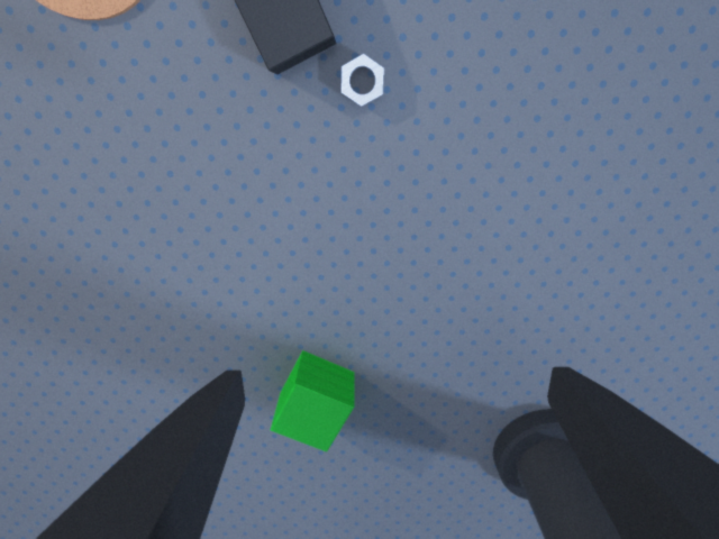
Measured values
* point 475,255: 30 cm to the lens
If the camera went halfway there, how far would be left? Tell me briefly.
It works out to 15 cm.

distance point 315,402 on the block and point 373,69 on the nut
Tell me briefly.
I get 21.7 cm.

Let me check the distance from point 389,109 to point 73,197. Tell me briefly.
It comes to 21.9 cm.

